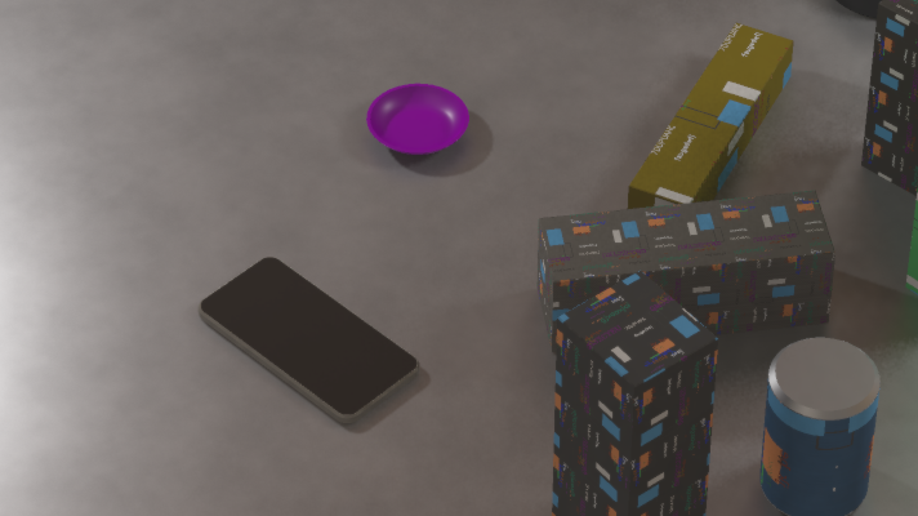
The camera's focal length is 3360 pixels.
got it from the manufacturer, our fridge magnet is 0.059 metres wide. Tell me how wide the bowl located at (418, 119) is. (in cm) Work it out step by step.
Depth ≈ 256.5 cm
Endpoints: (366, 119), (468, 119)
Span in pixels = 468 - 366 = 102 px
Physical span = depth · span in pixels / focal length = 256.5 · 102 / 3360 = 7.8 cm
